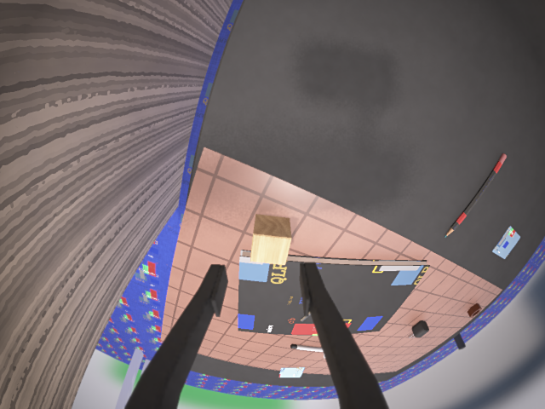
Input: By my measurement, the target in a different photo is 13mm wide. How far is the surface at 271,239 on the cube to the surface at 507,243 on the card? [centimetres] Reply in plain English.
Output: Somewhere around 41.7 cm.
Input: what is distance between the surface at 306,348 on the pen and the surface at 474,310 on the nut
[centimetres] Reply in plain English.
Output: Estimated: 39.5 cm.
